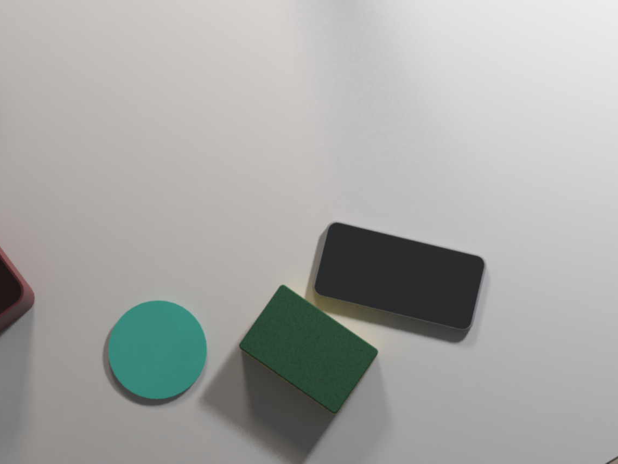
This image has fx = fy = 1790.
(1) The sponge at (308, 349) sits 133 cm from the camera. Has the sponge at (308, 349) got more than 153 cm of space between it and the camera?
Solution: No.
